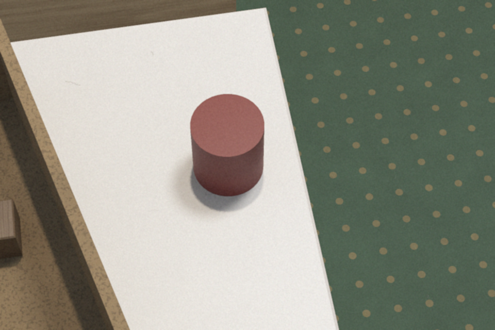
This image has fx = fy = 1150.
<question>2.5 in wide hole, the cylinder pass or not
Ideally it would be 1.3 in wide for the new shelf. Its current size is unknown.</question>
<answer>yes</answer>
